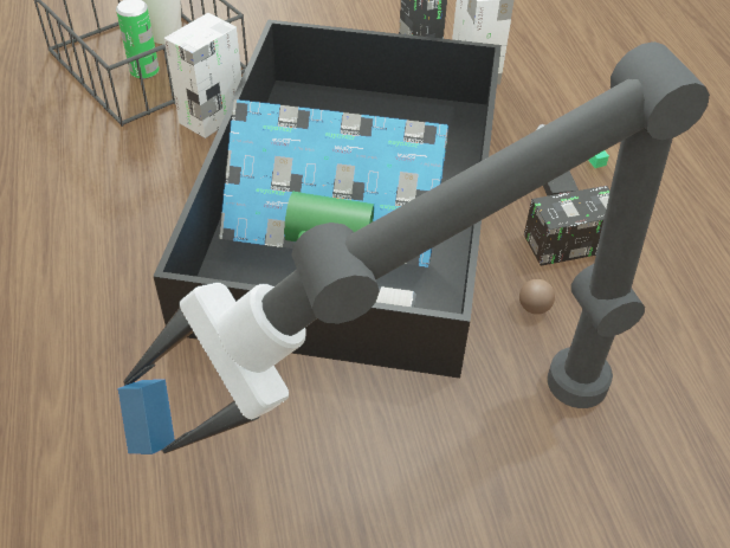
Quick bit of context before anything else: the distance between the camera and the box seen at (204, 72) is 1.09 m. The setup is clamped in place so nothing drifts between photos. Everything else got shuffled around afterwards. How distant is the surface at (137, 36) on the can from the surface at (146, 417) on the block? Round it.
0.69 m.

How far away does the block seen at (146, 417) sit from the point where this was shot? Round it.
0.68 m.

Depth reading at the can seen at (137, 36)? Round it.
1.19 m.

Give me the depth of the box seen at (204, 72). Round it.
1.09 m.

